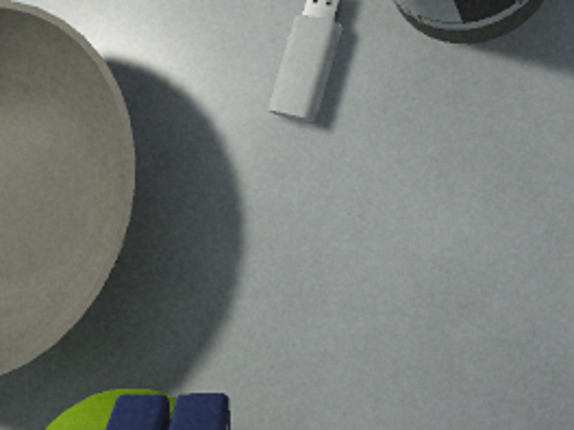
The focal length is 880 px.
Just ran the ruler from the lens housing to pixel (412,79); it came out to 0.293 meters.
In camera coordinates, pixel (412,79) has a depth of 0.293 meters.
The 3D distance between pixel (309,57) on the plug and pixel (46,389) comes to 0.153 meters.
